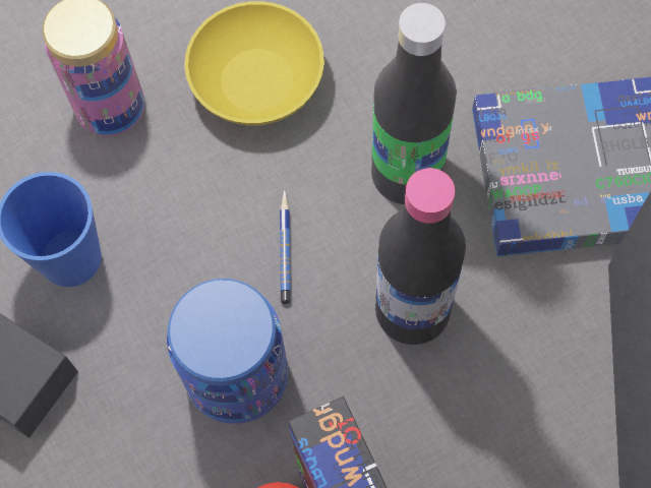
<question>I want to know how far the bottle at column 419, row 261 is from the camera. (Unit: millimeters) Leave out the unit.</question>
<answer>793</answer>
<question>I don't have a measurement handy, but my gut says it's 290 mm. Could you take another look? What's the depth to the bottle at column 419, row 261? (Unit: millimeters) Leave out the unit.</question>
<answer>793</answer>
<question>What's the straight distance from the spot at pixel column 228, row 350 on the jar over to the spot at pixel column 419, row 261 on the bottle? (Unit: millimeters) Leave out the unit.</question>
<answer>145</answer>
